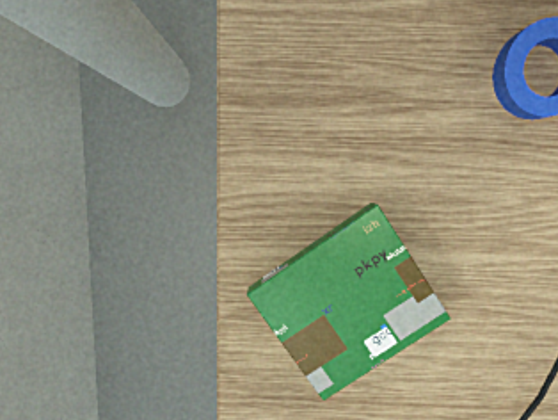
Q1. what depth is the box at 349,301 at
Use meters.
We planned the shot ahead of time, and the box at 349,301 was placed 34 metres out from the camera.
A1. About 0.338 metres, going by the photo. Is 34 metres a typo?

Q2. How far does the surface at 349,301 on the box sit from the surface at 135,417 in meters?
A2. About 0.861 metres apart.

